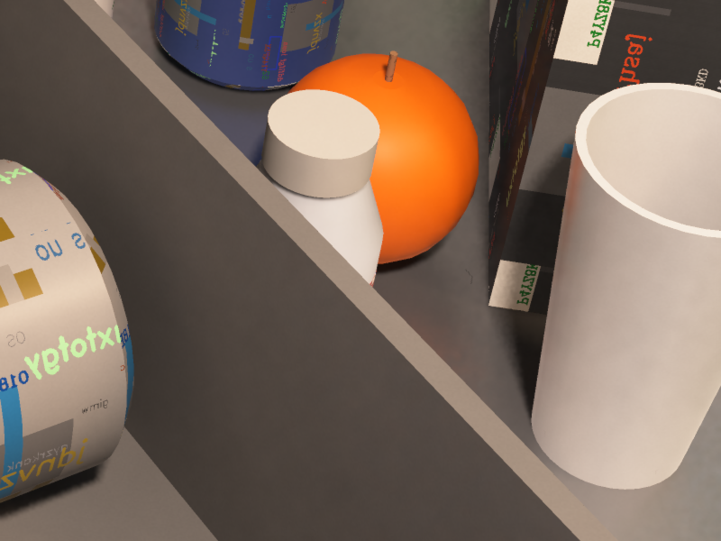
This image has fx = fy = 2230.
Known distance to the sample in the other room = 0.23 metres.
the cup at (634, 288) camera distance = 0.61 metres
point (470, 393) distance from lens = 0.51 metres
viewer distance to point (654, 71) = 0.66 metres
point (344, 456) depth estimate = 0.55 metres
